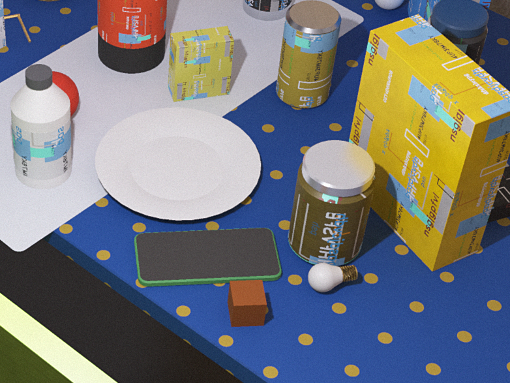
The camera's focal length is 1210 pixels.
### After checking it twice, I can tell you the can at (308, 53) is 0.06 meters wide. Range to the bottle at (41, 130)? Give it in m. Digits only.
1.25

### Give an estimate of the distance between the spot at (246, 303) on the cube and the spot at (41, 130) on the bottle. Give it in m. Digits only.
0.28

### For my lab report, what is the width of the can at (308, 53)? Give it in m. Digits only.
0.06

